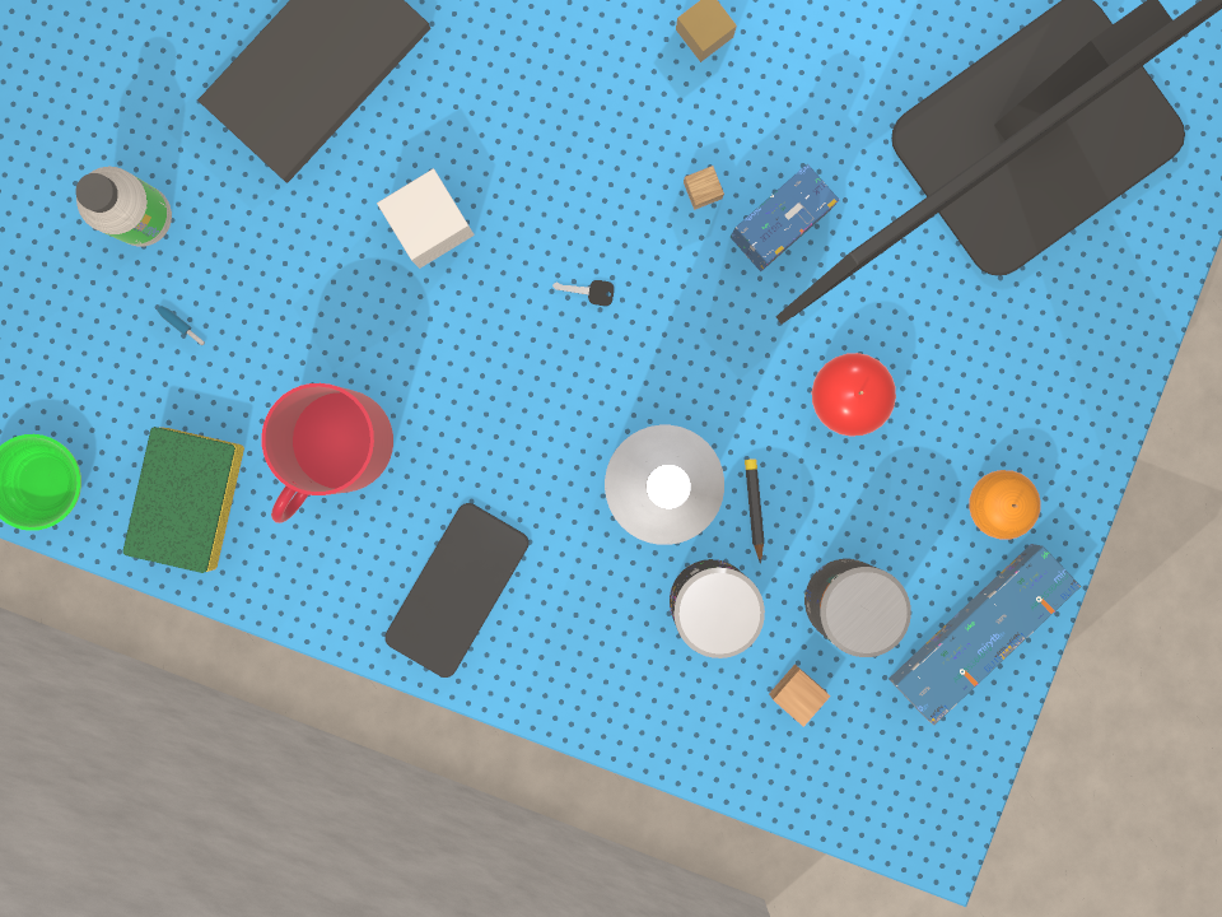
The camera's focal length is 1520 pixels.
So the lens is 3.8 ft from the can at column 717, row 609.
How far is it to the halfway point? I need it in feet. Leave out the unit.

1.9

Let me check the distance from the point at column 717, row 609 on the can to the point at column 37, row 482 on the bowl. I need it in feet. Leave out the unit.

1.9

